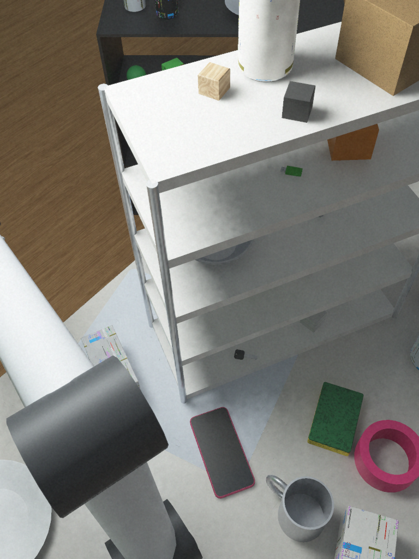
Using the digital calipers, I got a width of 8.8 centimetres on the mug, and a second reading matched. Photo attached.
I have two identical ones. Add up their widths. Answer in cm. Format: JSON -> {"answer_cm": 17.6}
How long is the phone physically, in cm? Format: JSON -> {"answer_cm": 14.6}
